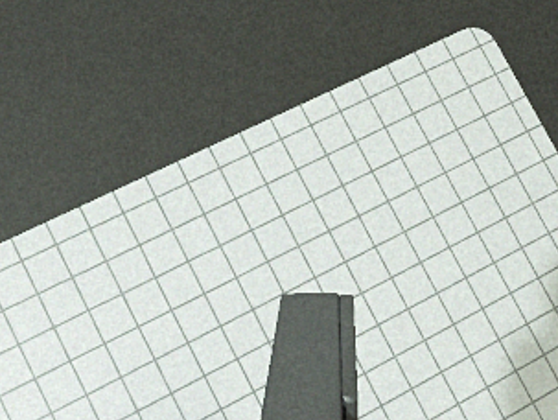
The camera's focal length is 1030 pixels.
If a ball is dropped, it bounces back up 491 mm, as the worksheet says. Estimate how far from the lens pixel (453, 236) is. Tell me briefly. Roughly 438 mm.
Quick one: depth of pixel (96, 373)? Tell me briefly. 403 mm.
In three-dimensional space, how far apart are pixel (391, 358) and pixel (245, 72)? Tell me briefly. About 135 mm apart.
